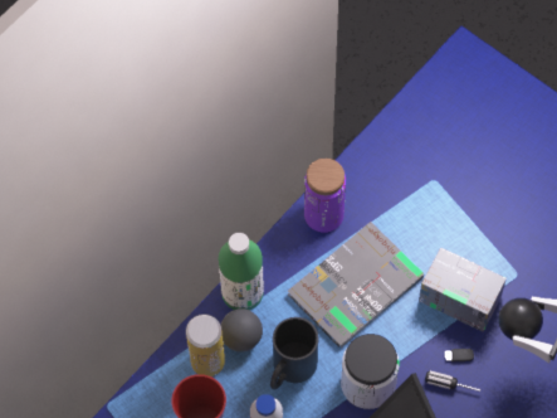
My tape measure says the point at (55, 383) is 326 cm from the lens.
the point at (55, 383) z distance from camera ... 326 cm
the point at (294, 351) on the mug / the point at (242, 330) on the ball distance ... 10 cm
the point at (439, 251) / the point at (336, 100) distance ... 127 cm
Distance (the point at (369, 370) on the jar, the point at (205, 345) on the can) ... 25 cm
